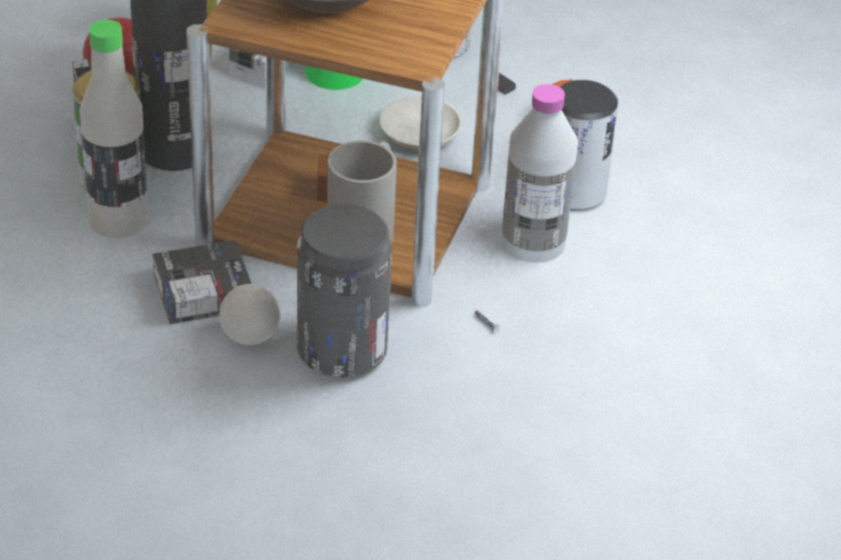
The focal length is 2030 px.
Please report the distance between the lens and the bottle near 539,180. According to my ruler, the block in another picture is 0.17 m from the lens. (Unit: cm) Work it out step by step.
Physical span ≈ 6.4 cm
Edge pixels: (506, 170), (573, 176)
Apparent span = √((573 − 506)² + (176 − 170)²) = 67 px
Distance = focal length × physical span / apparent span = 2030 × 6.4 / 67 = 193.9 cm
